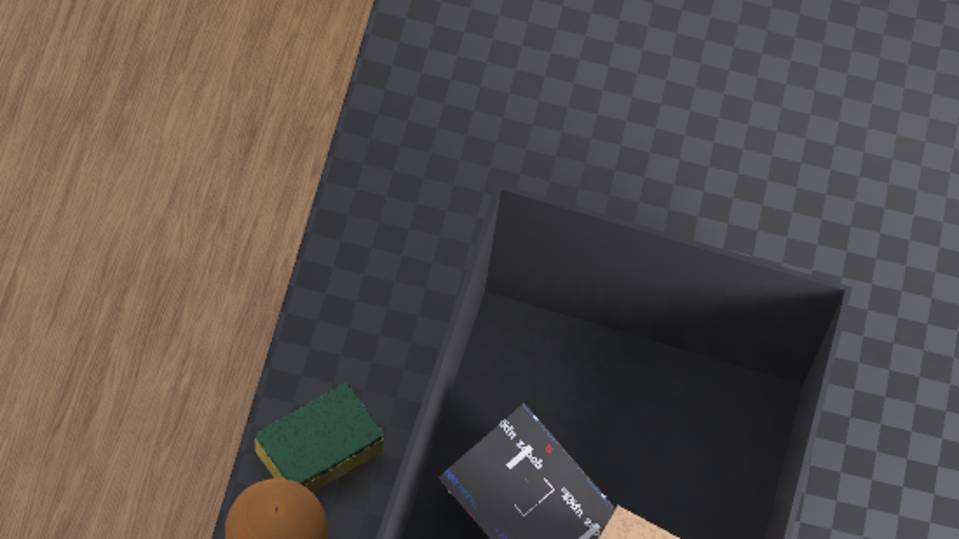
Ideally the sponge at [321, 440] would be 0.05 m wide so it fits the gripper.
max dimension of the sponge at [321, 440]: 0.09 m
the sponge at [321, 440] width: 0.06 m
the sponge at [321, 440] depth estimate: 1.89 m
